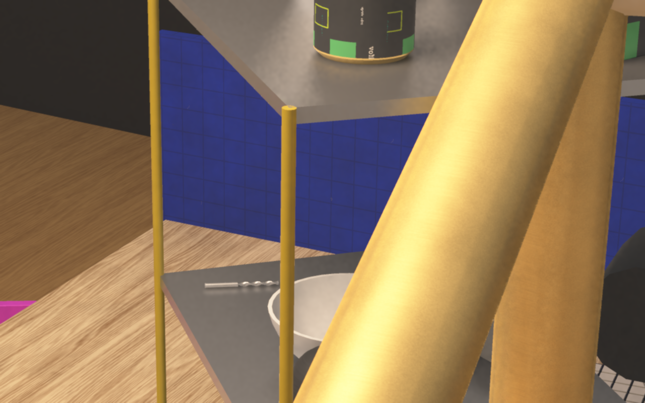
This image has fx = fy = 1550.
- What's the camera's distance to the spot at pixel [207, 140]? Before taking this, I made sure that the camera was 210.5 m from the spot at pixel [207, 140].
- I think there's been a mix-up: it looks like 210.5 cm, not 210.5 m.
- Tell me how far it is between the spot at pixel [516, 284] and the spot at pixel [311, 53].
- about 22.6 cm
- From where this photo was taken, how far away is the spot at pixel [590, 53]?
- about 75.7 cm
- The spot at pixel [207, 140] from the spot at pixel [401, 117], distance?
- about 29.3 cm
